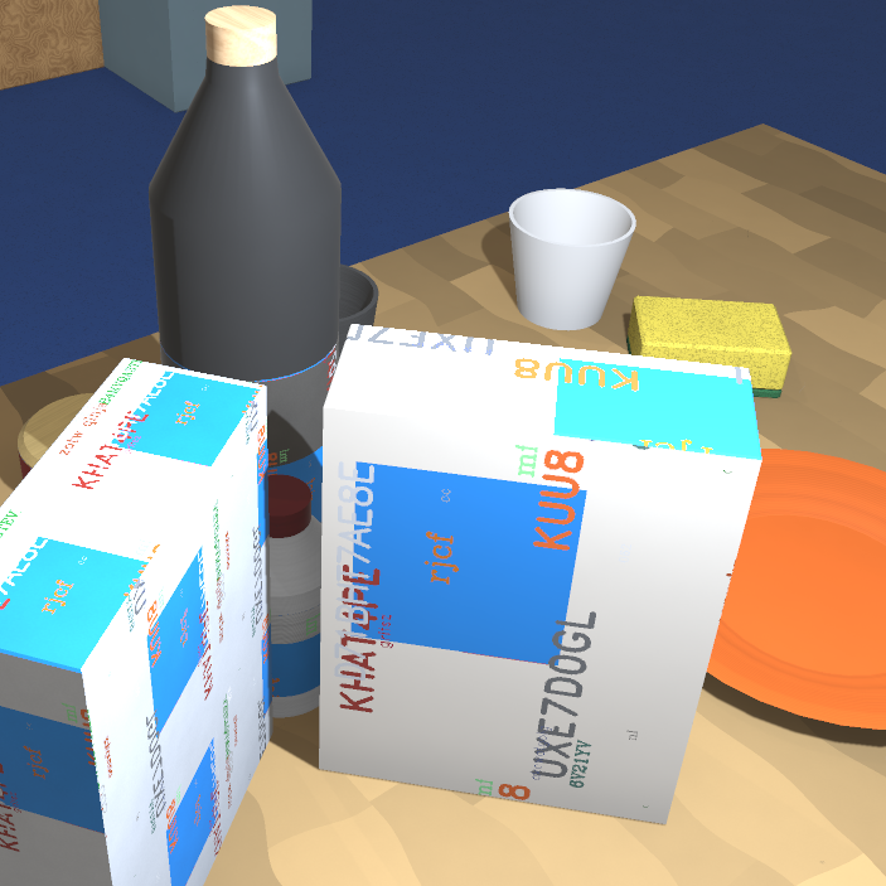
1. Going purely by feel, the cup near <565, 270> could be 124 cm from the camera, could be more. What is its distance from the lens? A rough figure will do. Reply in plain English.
The distance between the lens and the cup near <565, 270> is 89 cm.
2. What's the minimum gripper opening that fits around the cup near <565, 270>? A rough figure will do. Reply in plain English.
The span of the cup near <565, 270> from edge to edge is 8 cm.
